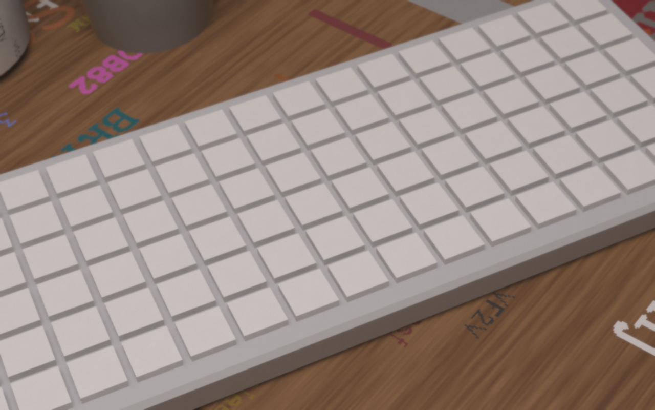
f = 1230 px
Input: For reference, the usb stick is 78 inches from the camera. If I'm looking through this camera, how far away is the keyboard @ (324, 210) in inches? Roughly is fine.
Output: 18 inches
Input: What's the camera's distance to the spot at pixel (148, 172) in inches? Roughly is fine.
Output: 19 inches
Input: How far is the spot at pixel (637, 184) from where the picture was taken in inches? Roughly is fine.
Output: 18 inches
